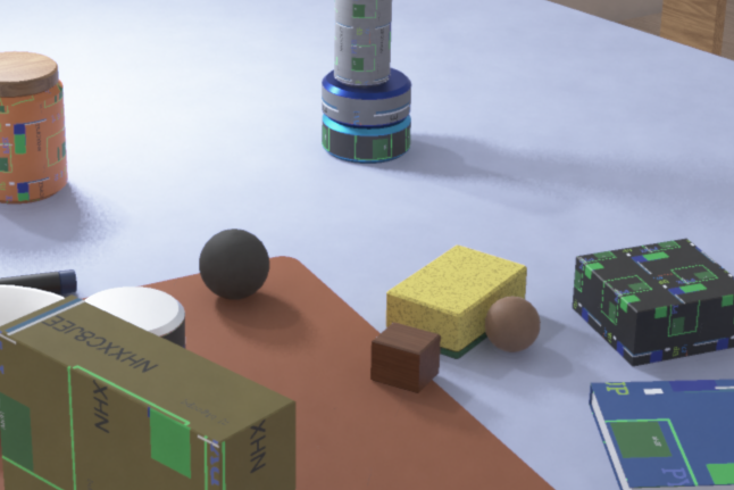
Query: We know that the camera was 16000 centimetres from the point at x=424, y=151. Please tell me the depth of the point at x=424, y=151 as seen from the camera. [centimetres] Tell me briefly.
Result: 16000 centimetres can't be right. It looks like about 180.4 centimetres.
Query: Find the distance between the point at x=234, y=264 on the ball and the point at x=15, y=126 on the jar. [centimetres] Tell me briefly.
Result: About 27.7 centimetres apart.
